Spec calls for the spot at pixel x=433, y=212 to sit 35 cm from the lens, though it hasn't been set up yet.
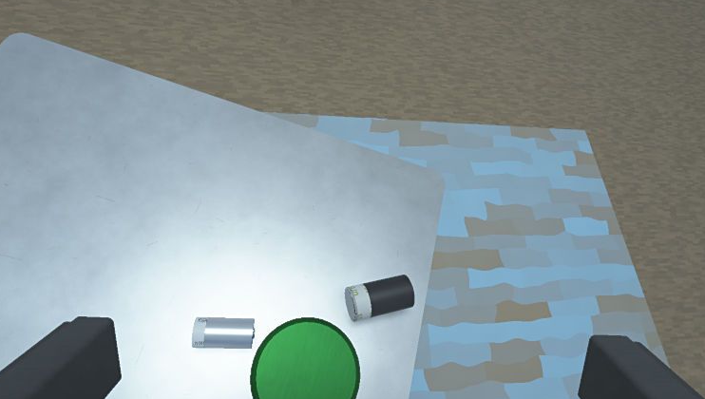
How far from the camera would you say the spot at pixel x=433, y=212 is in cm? 46 centimeters
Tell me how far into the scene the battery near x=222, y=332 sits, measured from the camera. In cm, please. 34 centimeters
